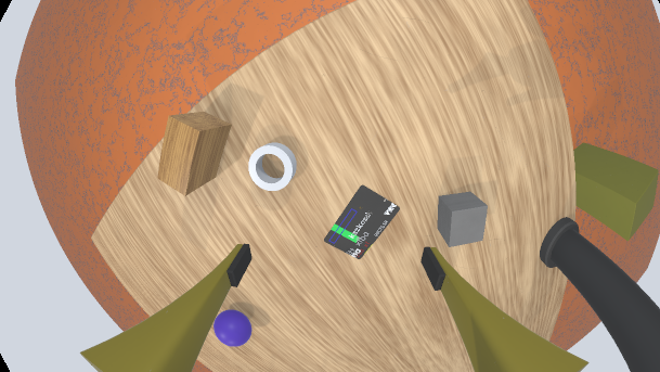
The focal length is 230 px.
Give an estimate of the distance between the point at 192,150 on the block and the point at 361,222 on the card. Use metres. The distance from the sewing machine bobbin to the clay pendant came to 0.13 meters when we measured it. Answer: 0.197
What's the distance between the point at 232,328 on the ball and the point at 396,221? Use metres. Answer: 0.294
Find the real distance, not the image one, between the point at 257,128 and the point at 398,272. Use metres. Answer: 0.251
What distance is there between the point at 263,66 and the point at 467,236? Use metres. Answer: 0.283
